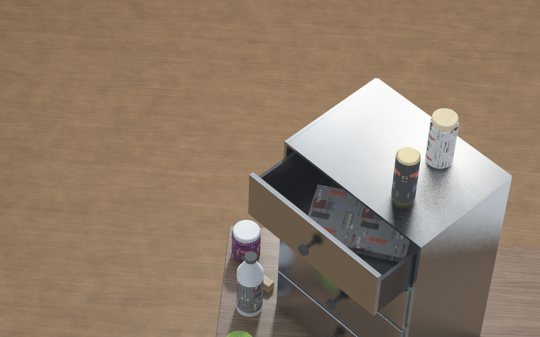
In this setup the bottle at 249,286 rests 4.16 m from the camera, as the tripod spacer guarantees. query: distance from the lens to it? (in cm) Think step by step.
Distance = 416.0 cm (from the question)
There's nothing to calculate: the depth is 416.0 cm.
